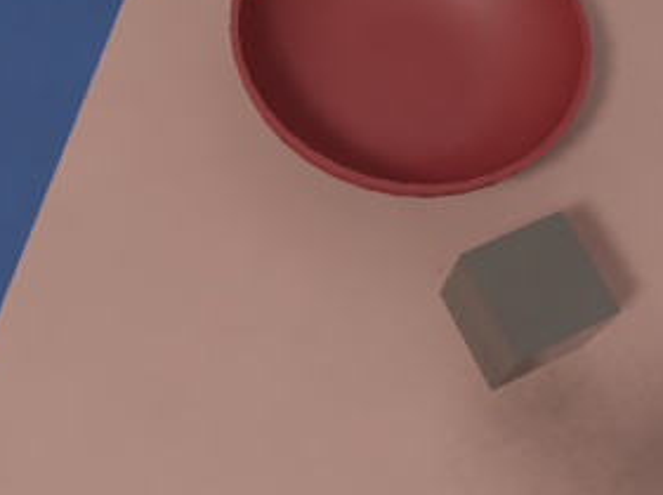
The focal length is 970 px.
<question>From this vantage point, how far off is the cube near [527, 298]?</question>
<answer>Approx. 31.6cm.</answer>
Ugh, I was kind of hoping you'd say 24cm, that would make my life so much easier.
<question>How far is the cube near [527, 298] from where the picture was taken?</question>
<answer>Approx. 31.6cm.</answer>
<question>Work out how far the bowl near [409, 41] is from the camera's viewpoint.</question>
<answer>Approx. 39.3cm.</answer>
